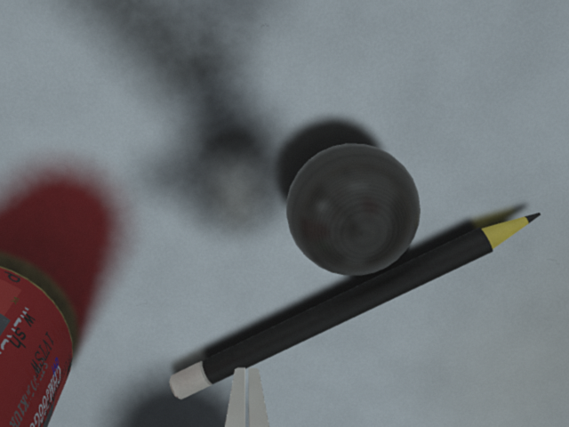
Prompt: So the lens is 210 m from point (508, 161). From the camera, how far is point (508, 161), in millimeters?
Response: It looks closer to 210 millimeters, so I'd double-check that 210 m.

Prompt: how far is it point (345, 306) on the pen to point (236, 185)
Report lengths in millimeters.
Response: approximately 56 millimeters

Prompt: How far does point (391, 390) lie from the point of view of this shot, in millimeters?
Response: approximately 238 millimeters

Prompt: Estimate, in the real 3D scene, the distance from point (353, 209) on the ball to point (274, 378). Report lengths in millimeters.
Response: approximately 92 millimeters

